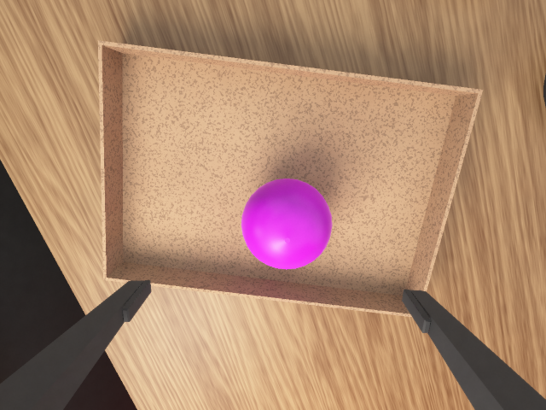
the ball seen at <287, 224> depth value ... 21 cm
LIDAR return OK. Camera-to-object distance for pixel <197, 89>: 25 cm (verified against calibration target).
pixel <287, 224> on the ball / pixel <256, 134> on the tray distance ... 9 cm
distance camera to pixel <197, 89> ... 25 cm
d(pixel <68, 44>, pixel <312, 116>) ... 19 cm
